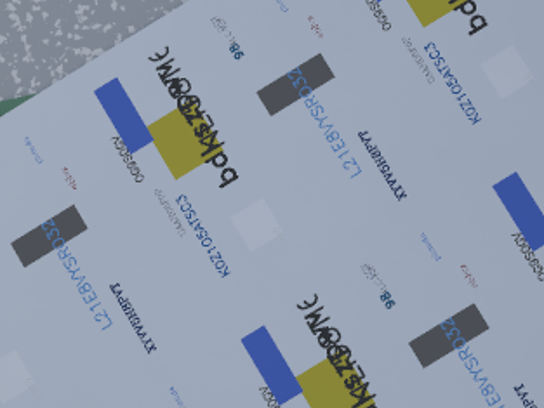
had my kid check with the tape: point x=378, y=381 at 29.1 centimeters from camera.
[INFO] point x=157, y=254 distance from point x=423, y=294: 10.2 centimeters
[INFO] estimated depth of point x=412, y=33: 29.1 centimeters
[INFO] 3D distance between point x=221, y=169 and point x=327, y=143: 4.2 centimeters
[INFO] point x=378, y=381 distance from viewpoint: 29.1 centimeters
